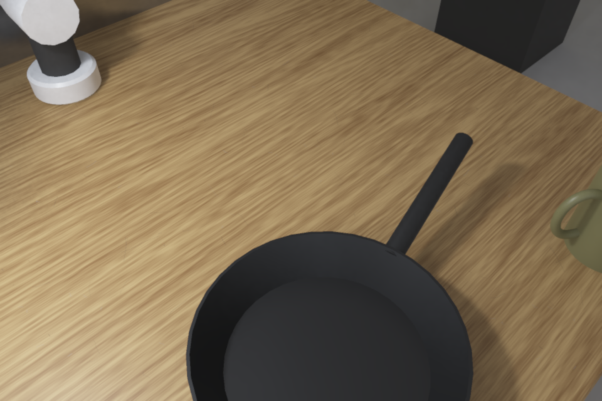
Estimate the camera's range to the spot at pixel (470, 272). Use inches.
Roughly 22 inches.
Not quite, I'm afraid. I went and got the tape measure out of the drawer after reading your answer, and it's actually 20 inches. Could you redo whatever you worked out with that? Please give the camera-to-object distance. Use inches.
20 inches.
